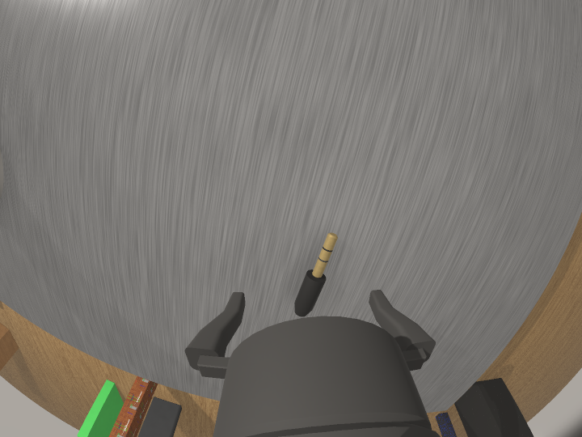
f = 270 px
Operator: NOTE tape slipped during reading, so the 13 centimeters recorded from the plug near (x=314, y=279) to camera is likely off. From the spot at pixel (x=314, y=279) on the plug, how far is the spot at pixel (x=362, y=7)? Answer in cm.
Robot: approximately 16.2 centimetres
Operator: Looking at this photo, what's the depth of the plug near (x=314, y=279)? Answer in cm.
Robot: approximately 16.2 centimetres
